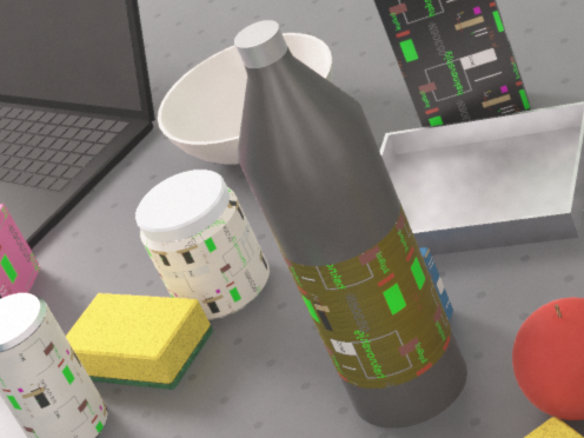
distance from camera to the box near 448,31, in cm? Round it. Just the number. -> 131
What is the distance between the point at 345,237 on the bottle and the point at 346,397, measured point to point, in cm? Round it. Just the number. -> 19
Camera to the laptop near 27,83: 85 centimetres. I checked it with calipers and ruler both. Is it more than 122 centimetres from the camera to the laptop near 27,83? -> no
